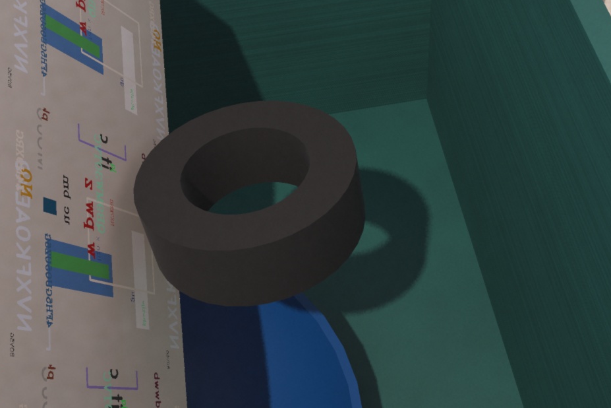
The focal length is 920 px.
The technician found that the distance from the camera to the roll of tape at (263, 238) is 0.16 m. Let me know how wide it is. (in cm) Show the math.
Depth = 16.0 cm (from the question)
Endpoints: (147, 238), (357, 168)
Size in pixels = √((357 − 147)² + (238 − 168)²) = 221 px
True size = depth × size in pixels / focal length = 16.0 × 221 / 920 = 3.8 cm
